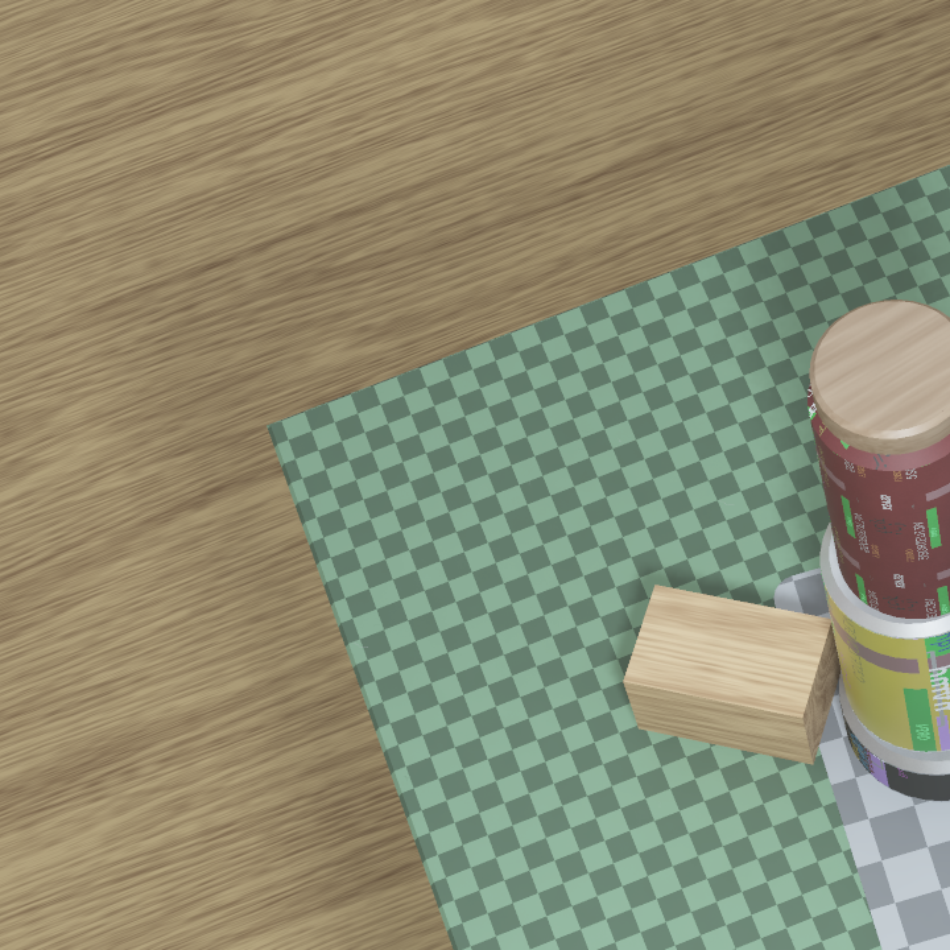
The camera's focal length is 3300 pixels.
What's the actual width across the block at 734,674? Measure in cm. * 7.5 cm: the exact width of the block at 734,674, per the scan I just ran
7.5
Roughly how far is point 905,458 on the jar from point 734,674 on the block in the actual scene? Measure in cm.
20.7
